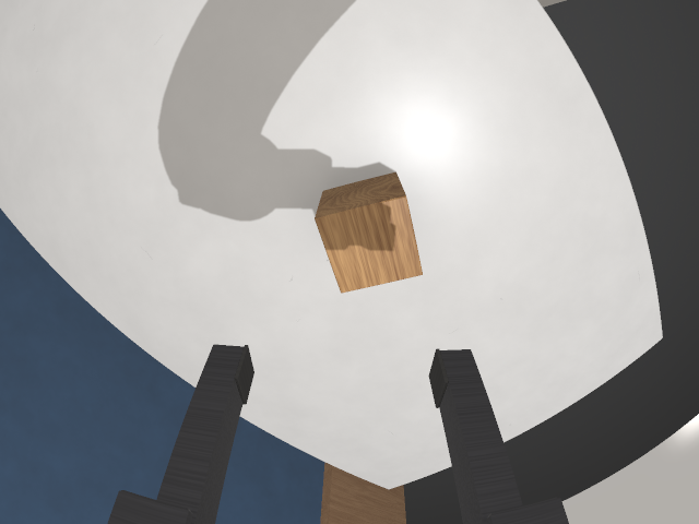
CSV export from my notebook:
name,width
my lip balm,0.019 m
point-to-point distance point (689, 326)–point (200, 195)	2.657 m.
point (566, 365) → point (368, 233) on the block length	0.338 m.
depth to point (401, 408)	0.393 m.
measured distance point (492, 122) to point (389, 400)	0.32 m.
